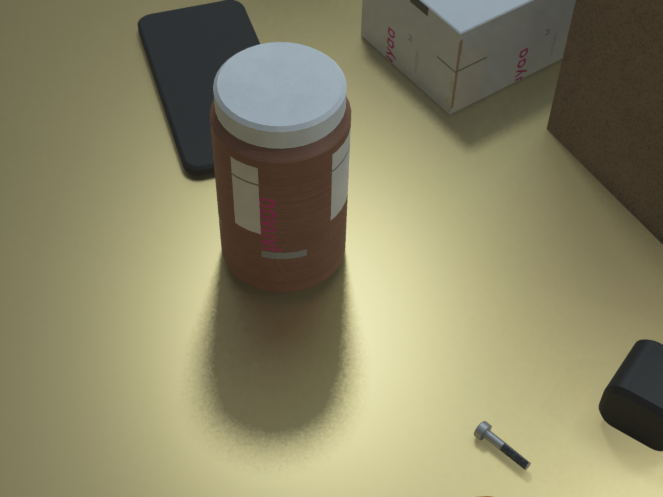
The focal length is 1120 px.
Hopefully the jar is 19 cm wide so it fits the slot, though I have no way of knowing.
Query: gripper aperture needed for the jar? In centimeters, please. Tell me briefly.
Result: Looks like 6.9 cm.
